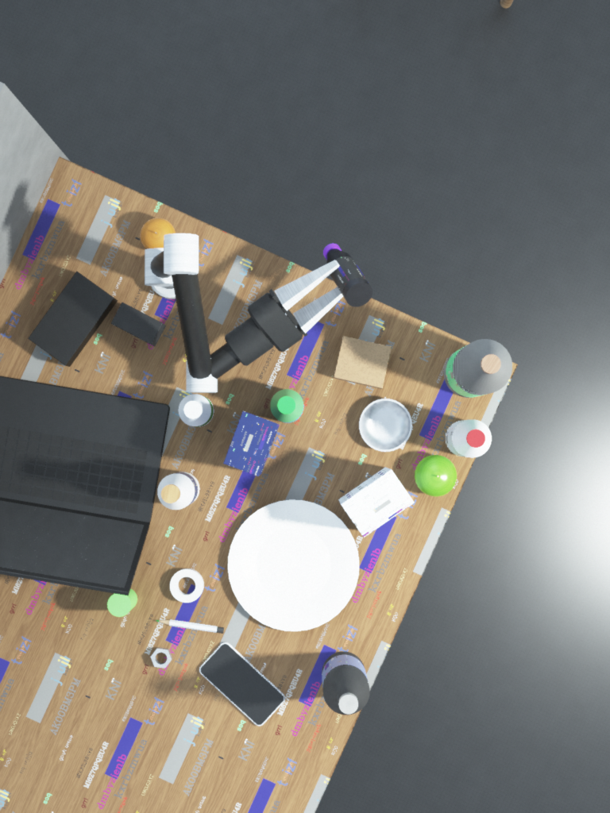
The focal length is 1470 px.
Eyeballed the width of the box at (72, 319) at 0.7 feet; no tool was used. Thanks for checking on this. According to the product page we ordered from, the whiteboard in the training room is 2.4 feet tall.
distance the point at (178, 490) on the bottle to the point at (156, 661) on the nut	1.3 feet
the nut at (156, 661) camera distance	8.4 feet
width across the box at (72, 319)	0.3 feet
